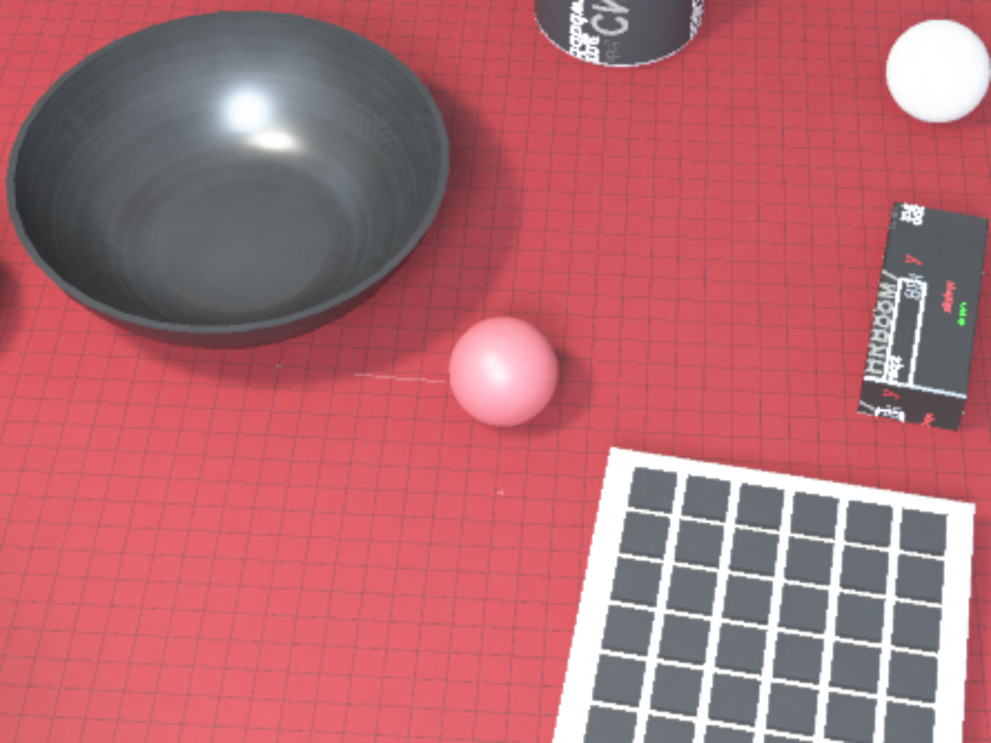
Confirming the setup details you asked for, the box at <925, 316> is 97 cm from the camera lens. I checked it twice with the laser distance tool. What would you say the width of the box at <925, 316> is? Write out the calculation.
Depth ≈ 97.0 cm (given)
Opposite edges: (876, 308), (973, 324)
Size in the image = √((973 − 876)² + (324 − 308)²) = 98 px
Focal length ≈ 2080 px
Physical size = depth × size in the image / focal length = 97.0 × 98 / 2080 = 4.6 cm
